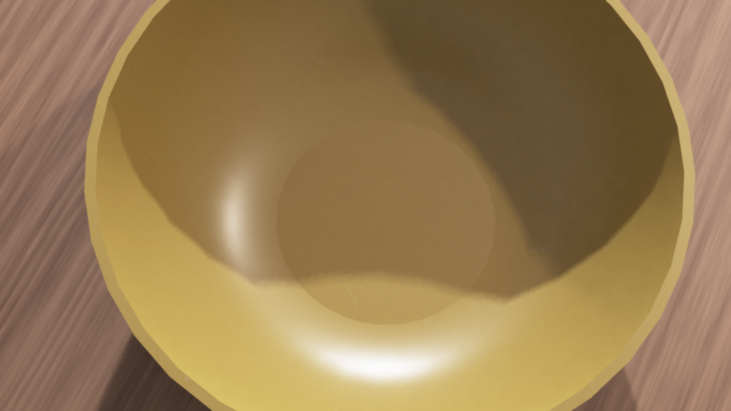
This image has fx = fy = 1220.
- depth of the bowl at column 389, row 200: 38 centimetres
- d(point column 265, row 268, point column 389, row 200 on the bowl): 4 centimetres
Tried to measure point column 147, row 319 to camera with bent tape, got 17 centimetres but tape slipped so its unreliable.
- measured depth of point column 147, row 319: 32 centimetres
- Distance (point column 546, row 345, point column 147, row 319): 11 centimetres
